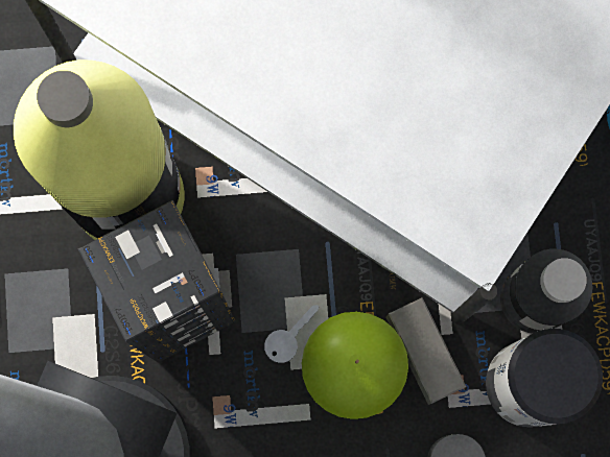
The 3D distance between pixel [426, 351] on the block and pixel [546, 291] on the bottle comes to 12.3 cm.
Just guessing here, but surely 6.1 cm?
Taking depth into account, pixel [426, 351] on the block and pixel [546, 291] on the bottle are 12.3 cm apart.
